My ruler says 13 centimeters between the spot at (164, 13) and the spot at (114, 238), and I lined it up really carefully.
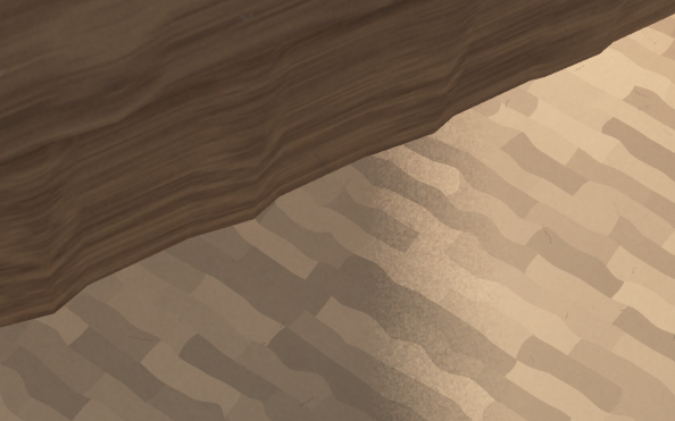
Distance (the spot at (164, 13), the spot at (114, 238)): 13 centimeters
